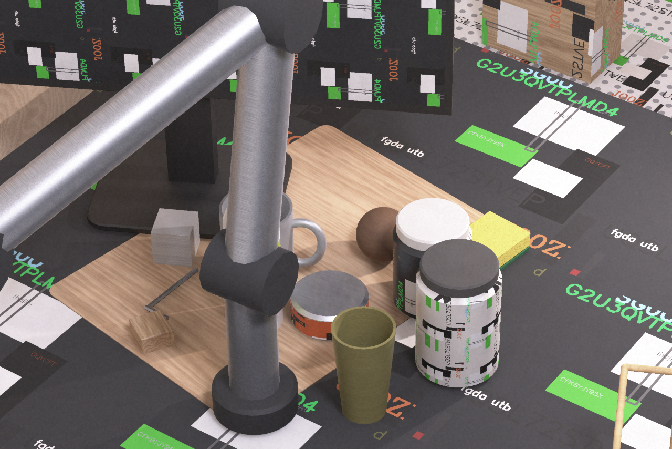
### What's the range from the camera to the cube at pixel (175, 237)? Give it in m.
Approximately 2.57 meters

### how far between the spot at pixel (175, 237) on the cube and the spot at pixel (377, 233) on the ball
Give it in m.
Approximately 0.22 meters

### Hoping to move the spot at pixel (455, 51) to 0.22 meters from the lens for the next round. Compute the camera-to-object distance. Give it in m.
Approximately 2.92 meters

